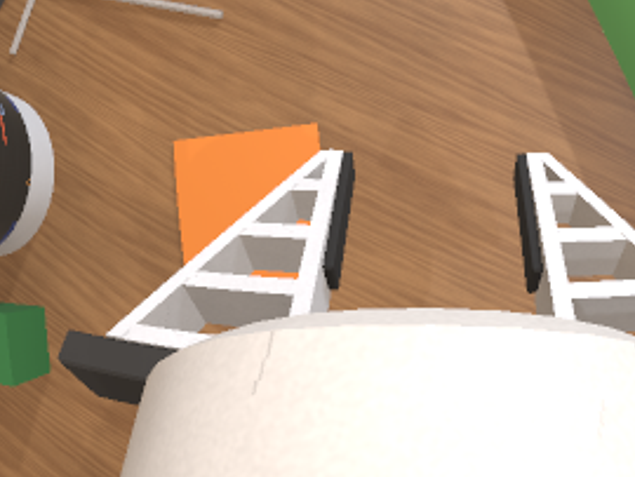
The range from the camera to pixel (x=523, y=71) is 16.7 cm.
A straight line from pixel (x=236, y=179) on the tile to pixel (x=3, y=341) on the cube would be 9.7 cm long.
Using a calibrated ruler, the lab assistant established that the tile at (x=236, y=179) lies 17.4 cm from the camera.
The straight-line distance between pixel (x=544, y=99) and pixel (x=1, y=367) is 20.1 cm.
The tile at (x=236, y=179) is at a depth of 17.4 cm.
